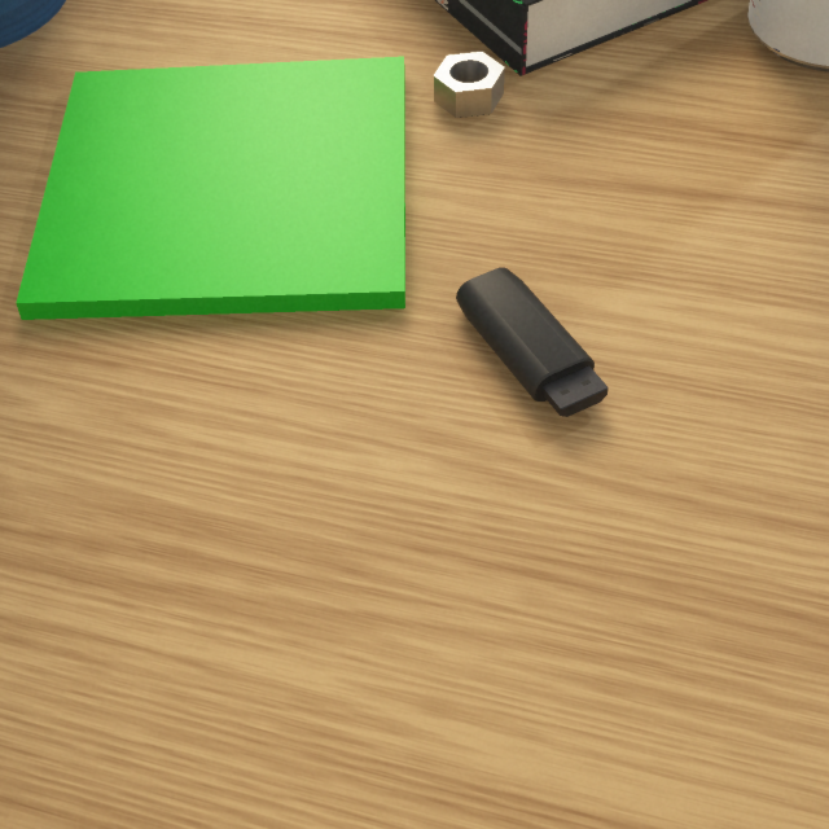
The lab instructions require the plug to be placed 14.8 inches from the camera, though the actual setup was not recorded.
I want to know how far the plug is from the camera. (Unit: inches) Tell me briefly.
Estimated at 13.9 inches.

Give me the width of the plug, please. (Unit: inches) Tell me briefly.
Around 0.7 inches, I'd say.

